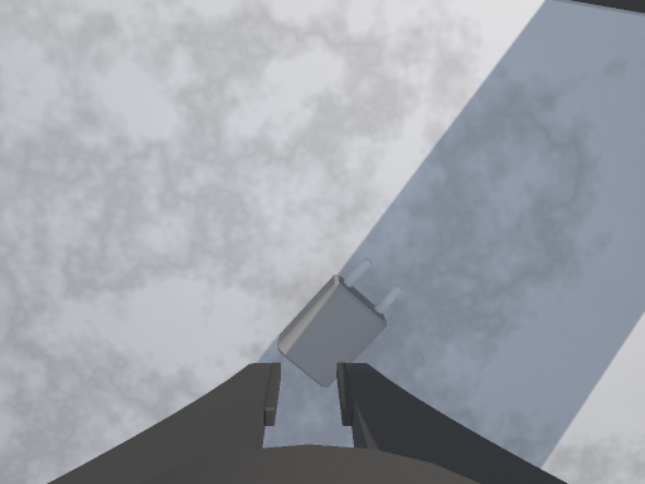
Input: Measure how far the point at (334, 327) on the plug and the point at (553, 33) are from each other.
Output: Roughly 6in.
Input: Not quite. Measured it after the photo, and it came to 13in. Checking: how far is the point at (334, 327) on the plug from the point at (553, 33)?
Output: I get 13in.
